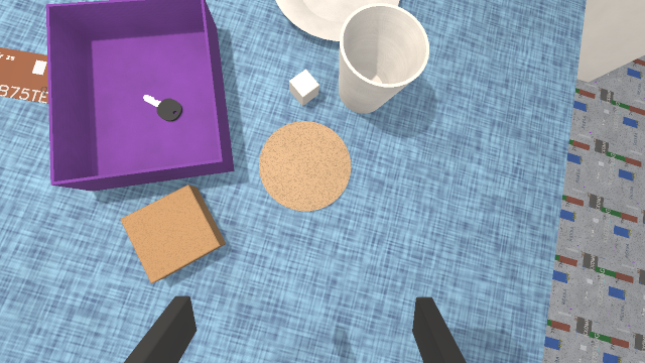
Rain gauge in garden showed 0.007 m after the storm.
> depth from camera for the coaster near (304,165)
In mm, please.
294 mm
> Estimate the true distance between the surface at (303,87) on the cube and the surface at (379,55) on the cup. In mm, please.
92 mm
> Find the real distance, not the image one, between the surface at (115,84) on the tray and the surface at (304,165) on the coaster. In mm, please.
226 mm
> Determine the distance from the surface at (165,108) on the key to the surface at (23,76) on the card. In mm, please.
155 mm
